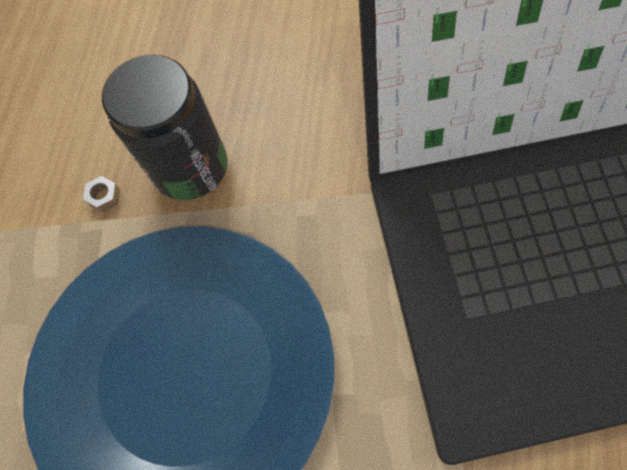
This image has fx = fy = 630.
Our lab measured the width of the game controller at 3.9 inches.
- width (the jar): 2.7 inches
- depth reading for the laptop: 21.7 inches
